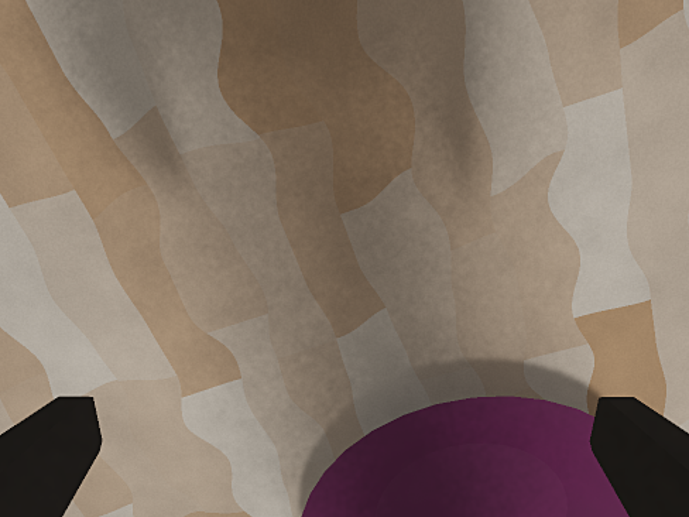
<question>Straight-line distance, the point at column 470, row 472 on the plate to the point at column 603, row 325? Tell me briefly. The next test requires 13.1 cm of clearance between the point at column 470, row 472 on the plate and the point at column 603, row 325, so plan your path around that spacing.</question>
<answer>~9 cm</answer>
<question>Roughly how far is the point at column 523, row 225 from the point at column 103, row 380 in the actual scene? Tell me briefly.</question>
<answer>approx 18.6 cm</answer>
